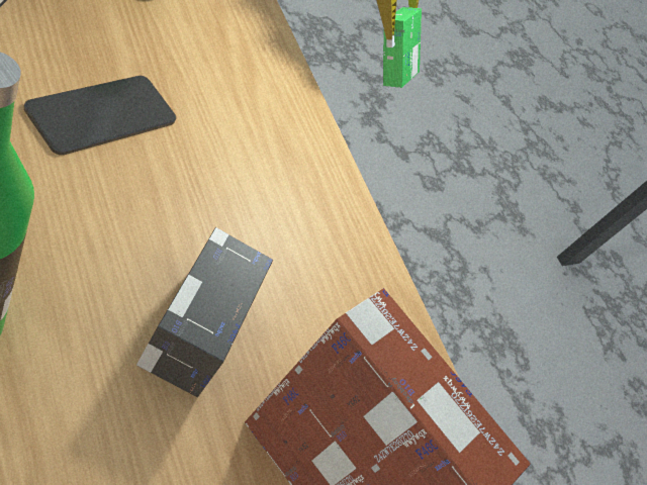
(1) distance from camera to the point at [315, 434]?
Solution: 25.4 inches
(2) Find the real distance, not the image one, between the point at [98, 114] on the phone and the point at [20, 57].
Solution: 4.4 inches
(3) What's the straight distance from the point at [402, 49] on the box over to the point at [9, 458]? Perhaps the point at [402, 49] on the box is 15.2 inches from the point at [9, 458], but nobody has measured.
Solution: 26.7 inches
